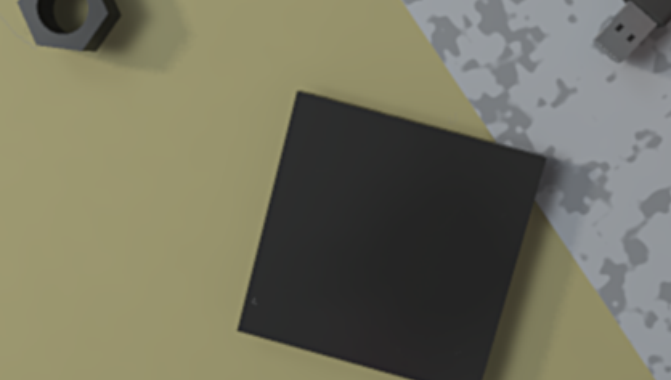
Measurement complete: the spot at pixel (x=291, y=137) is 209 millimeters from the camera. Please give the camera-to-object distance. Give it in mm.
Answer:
The depth is 209 millimeters.
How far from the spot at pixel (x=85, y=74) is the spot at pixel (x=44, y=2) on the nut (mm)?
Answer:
18 millimeters
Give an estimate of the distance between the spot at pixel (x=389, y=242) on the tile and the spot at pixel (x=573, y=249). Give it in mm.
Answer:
It comes to 41 millimeters.
